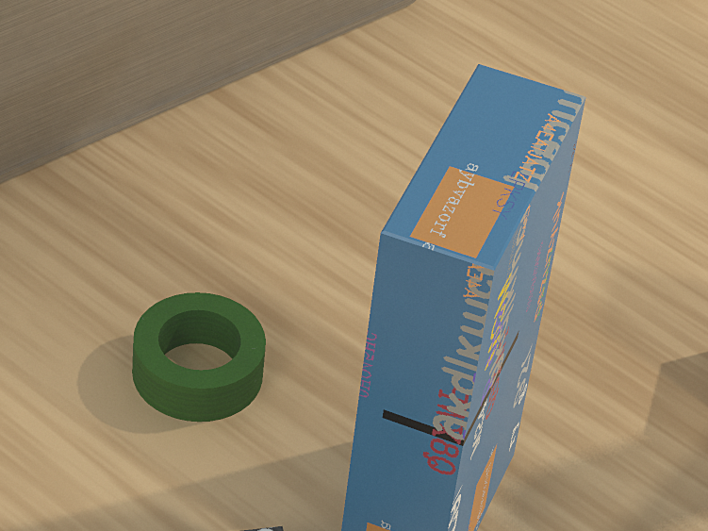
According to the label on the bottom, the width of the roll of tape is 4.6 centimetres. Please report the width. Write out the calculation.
Physical size = 4.6 cm (as stated)
So the width is 4.6 cm.
